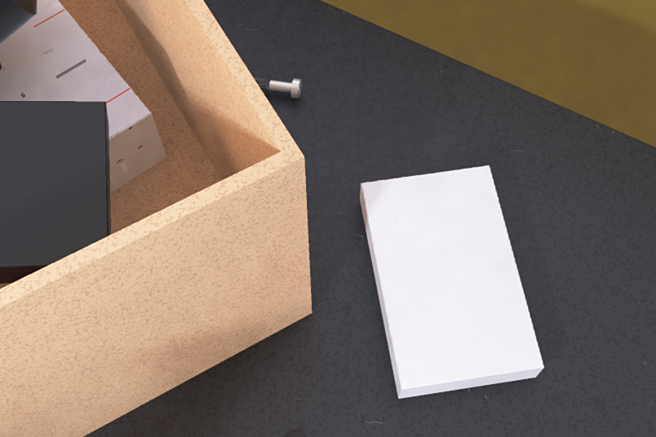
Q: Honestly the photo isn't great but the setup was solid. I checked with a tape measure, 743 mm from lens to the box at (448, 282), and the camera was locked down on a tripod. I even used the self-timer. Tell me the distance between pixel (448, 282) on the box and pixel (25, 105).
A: 381 mm.
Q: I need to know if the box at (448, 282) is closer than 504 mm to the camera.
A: Nope.
